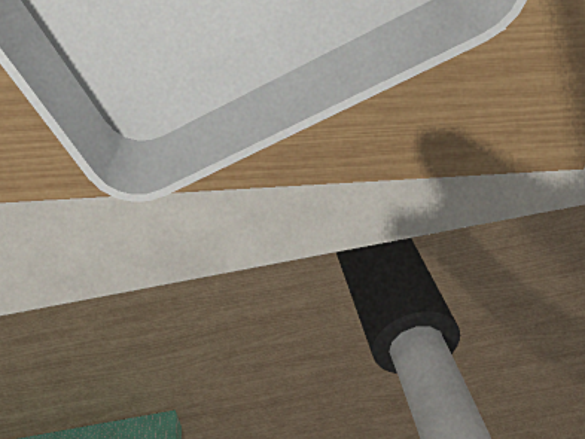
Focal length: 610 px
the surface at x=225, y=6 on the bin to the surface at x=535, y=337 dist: 169.6 centimetres
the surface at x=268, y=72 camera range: 45.7 centimetres
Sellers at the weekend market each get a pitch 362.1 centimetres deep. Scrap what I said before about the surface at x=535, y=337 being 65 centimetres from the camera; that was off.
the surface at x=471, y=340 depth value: 182.9 centimetres
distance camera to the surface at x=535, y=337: 186.3 centimetres
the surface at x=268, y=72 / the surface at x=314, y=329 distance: 132 centimetres
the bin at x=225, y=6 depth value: 42.5 centimetres
